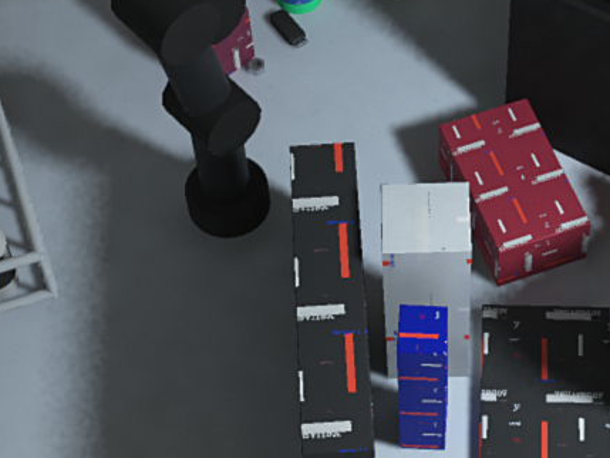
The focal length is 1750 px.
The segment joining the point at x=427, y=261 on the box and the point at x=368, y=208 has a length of 0.9 feet.
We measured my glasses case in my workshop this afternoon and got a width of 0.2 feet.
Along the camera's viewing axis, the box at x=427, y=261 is 4.7 feet out.
